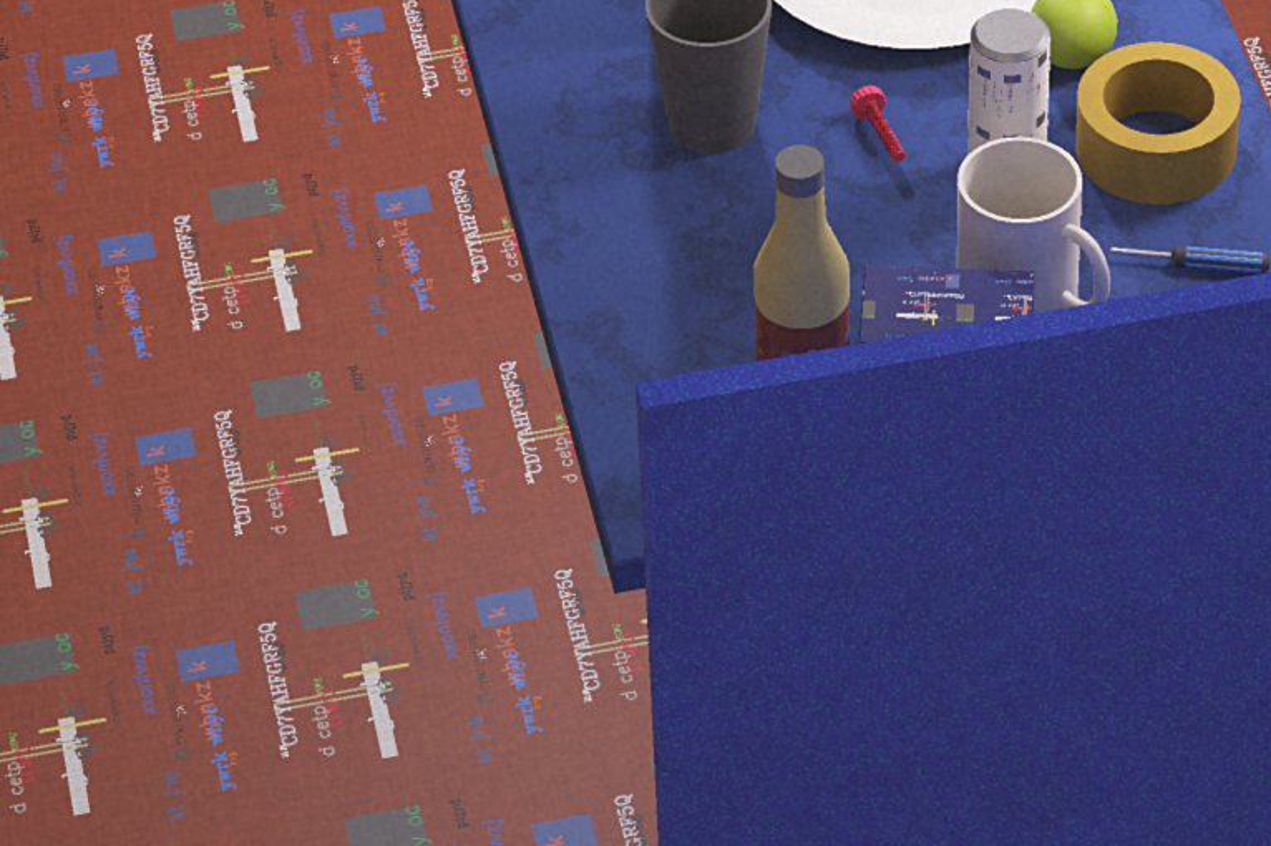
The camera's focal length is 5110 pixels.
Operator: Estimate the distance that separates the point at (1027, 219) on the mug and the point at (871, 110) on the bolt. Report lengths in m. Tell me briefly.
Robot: They're about 0.24 meters apart.
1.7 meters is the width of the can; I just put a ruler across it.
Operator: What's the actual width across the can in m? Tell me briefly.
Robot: I think there's been a mix-up: it looks like 0.05 meters, not 1.7 meters.
